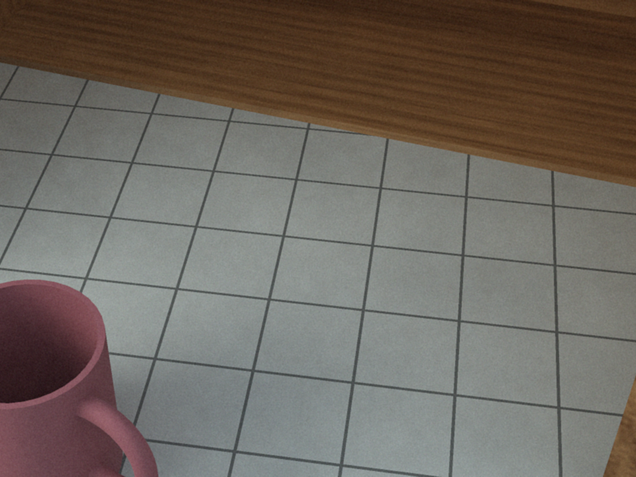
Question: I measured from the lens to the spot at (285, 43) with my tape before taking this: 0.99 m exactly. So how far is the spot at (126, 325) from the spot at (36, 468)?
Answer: 0.16 m

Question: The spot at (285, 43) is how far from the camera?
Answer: 0.99 m

